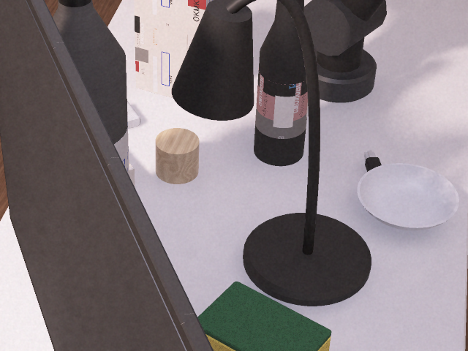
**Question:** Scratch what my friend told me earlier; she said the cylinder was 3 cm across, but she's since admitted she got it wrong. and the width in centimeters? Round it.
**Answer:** 5

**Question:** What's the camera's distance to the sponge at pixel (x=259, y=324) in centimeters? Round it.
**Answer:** 103

